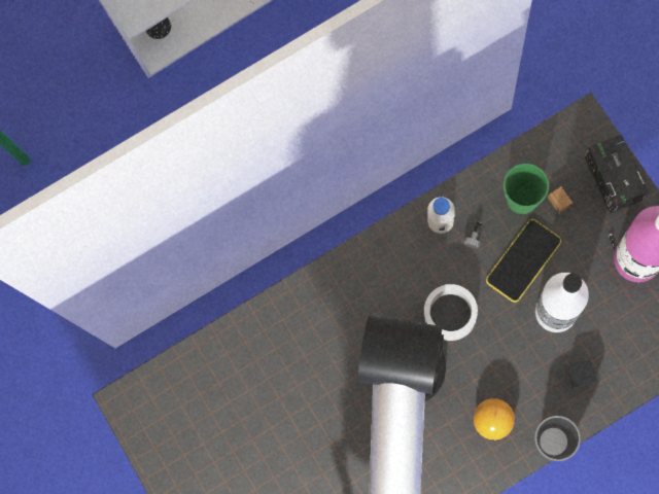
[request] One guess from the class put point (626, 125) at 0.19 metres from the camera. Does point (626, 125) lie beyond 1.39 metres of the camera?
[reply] Yes
